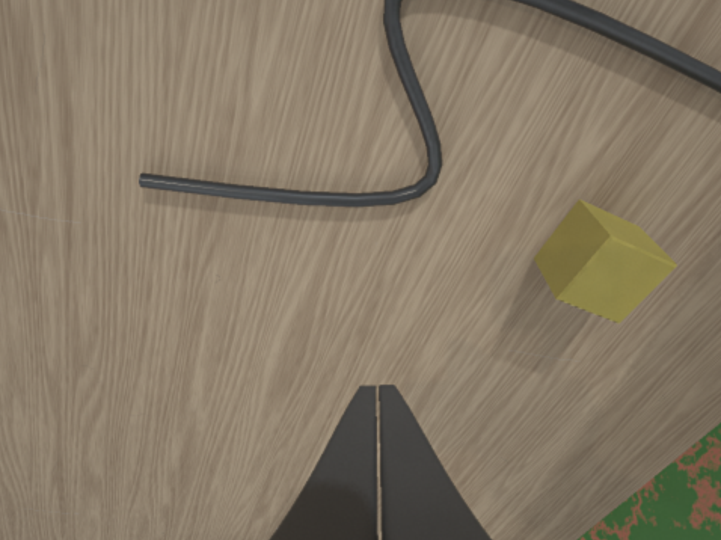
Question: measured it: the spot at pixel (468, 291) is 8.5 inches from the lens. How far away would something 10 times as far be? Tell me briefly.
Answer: That would be 85 inches.

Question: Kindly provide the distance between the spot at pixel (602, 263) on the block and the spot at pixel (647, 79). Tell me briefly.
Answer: 2.6 inches

